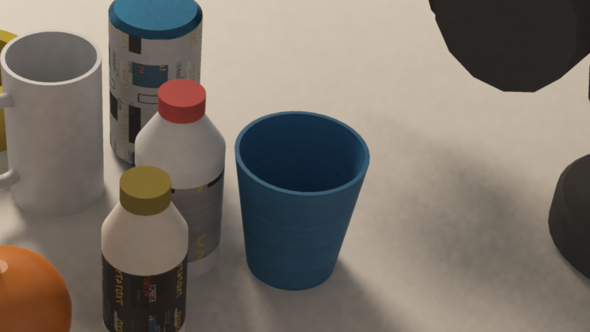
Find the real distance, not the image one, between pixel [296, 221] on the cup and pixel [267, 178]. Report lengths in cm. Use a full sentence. Pixel [296, 221] on the cup and pixel [267, 178] are 7.4 centimetres apart.
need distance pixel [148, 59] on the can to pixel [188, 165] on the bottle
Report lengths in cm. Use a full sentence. The segment joining pixel [148, 59] on the can and pixel [188, 165] on the bottle has a length of 11.4 centimetres.
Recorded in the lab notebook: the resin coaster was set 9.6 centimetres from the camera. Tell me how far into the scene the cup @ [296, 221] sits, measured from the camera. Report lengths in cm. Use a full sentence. Relative to the camera, the cup @ [296, 221] sits at a depth of 79.4 centimetres.
